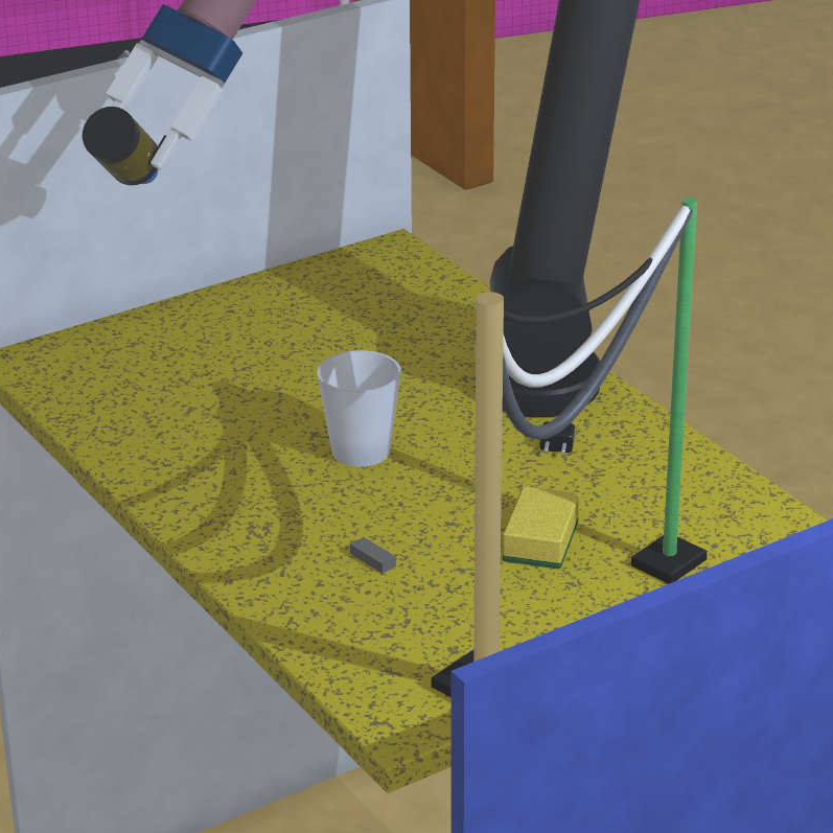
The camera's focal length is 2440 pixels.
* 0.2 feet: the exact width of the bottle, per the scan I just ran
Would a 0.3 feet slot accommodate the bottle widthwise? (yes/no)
Yes.
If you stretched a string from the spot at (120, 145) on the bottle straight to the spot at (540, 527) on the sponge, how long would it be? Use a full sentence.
A straight line from the spot at (120, 145) on the bottle to the spot at (540, 527) on the sponge would be 2.1 feet long.
